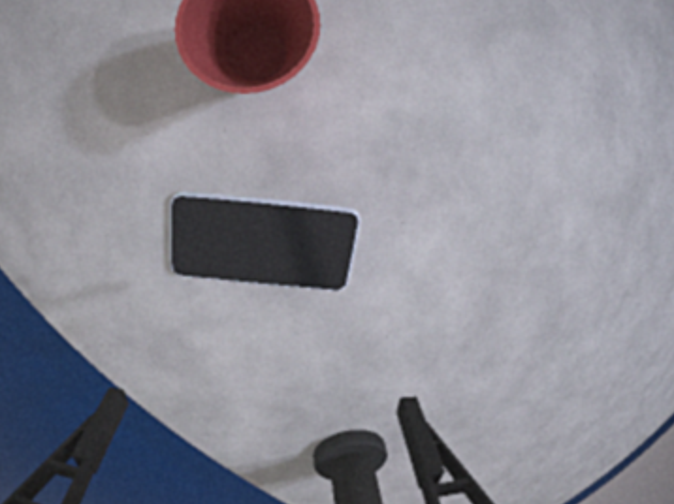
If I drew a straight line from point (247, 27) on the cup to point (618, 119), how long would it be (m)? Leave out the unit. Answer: 0.366
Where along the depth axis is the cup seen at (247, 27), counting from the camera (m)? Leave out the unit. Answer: 0.213
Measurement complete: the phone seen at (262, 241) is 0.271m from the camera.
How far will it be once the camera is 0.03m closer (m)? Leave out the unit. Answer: 0.241
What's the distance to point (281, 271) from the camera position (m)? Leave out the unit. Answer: 0.283
